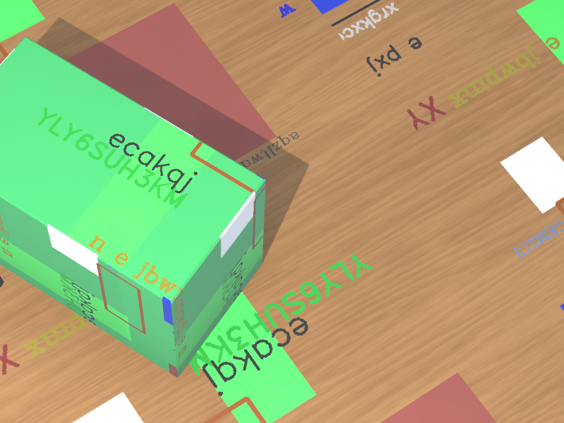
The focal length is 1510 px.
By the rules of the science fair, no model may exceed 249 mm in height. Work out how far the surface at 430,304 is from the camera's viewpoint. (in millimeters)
~661 mm
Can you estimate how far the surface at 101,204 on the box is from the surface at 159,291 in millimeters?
~44 mm
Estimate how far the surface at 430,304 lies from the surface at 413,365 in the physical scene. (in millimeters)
~30 mm
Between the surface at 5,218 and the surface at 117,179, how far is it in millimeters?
~51 mm
